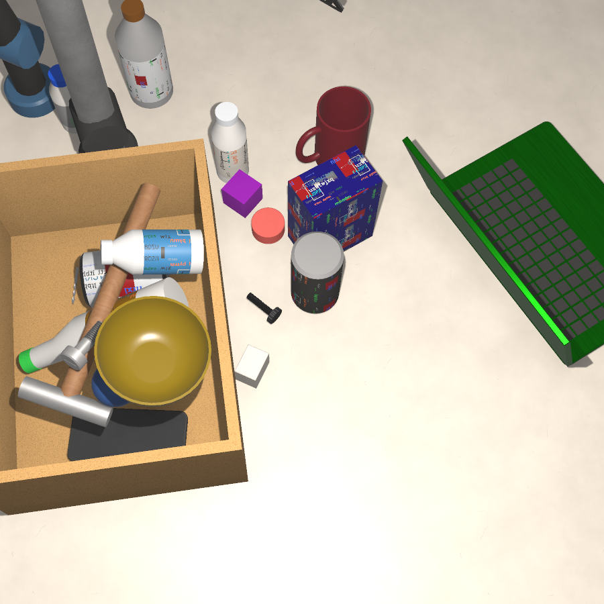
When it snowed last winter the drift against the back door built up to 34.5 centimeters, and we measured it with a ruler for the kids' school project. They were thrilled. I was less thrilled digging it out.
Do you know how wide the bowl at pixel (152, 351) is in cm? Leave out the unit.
13

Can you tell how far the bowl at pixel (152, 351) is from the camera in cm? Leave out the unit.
107.9

